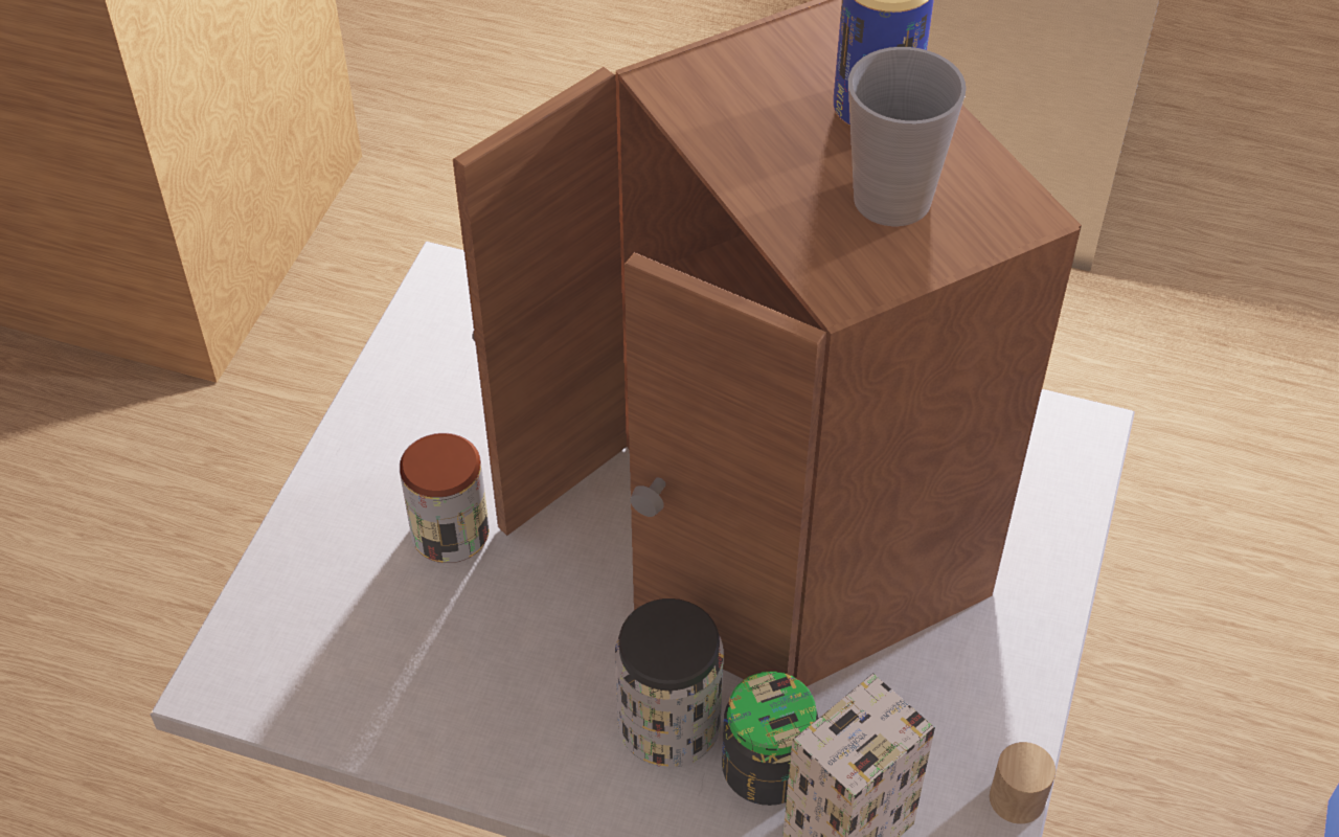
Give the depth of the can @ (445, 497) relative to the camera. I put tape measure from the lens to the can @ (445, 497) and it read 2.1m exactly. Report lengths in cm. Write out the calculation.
Distance ~ 210.0 cm, as given
So the depth is 210.0 cm.
